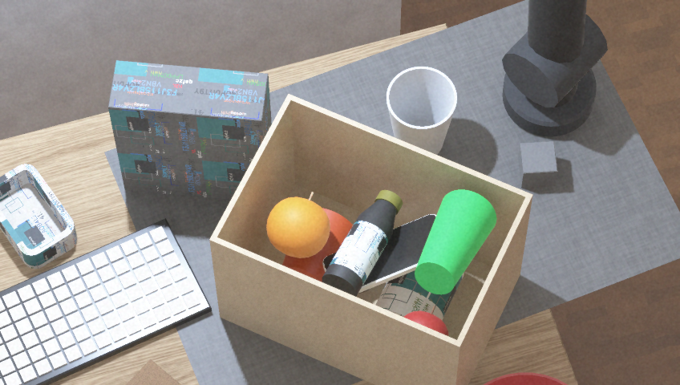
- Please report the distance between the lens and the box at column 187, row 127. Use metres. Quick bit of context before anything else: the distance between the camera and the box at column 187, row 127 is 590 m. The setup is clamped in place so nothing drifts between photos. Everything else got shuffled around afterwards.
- I think there's been a mix-up: it looks like 2.67 m, not 590 m.
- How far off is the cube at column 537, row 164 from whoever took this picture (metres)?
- Around 2.81 m.
